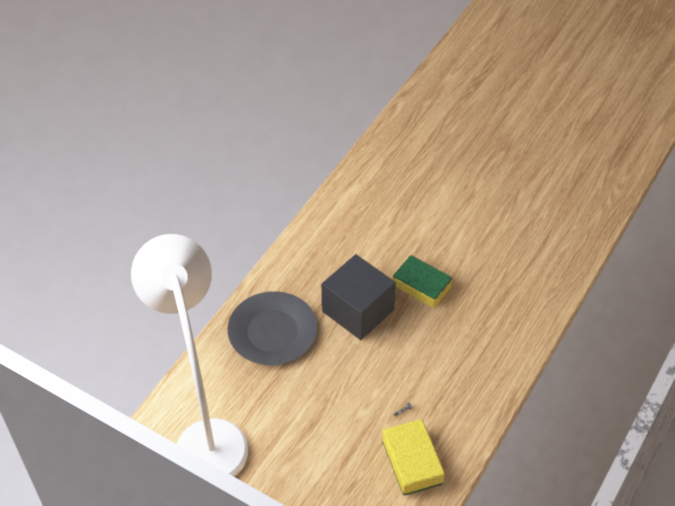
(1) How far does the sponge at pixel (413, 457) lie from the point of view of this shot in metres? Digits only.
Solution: 1.82
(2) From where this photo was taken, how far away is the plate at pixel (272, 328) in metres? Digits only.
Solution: 2.02
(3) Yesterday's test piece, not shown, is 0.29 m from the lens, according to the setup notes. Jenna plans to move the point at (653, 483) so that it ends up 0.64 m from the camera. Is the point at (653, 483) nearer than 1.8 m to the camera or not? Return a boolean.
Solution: False
